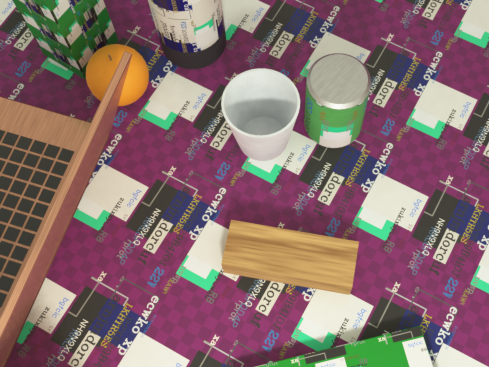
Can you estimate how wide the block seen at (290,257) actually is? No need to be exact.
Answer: 6 cm.
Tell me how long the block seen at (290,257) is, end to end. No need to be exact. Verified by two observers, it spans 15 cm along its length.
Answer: 15 cm.
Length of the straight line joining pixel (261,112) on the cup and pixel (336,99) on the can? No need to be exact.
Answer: 14 cm.
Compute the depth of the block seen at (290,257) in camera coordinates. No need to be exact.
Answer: 79 cm.
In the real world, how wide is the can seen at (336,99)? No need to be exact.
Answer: 7 cm.
